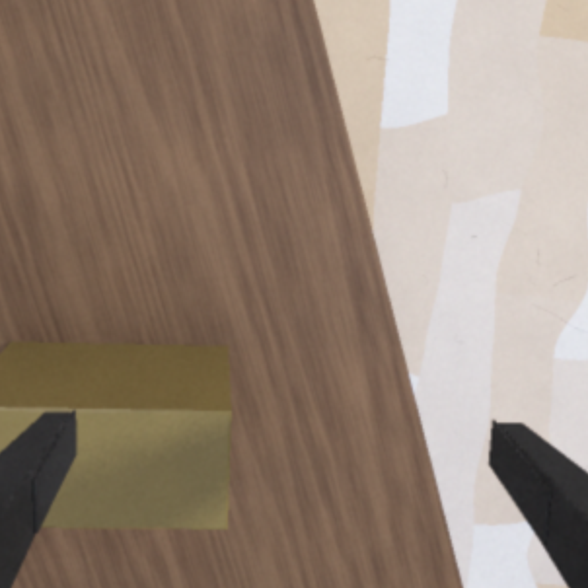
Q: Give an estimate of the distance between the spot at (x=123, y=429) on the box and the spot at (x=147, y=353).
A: About 2.1 in apart.
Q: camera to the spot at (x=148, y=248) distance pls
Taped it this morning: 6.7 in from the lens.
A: That's given as 6.7 in.
